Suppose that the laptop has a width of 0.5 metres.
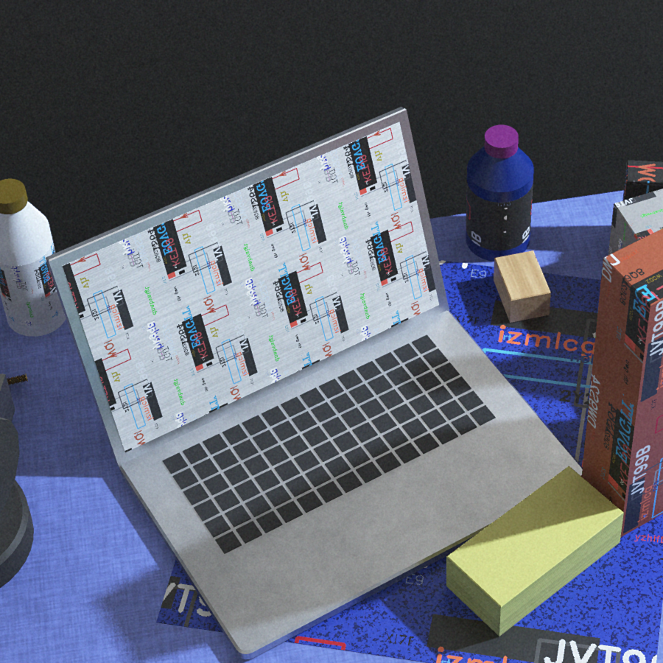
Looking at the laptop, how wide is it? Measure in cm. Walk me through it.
Real size = 50.0 cm (from the question)
So the width is 50.0 cm.
